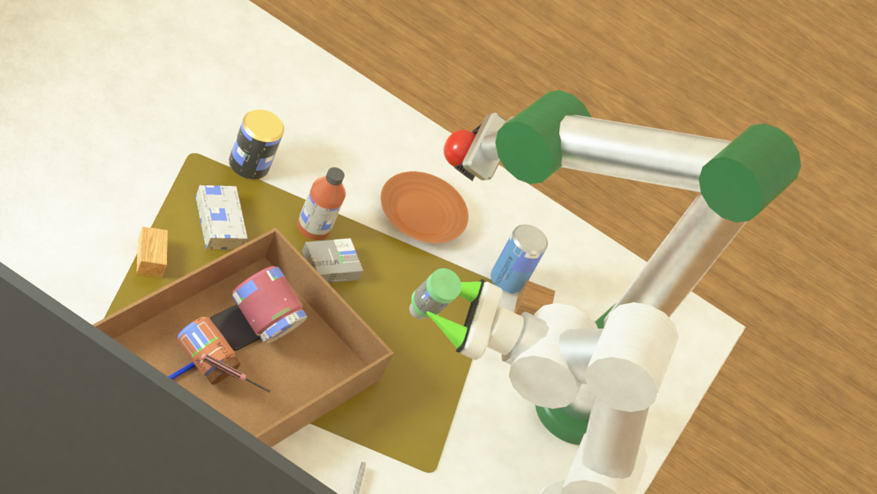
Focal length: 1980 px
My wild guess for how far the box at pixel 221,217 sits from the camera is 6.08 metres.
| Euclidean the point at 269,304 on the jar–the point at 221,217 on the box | 0.24 metres |
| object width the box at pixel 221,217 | 0.07 metres |
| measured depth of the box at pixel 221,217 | 3.34 metres |
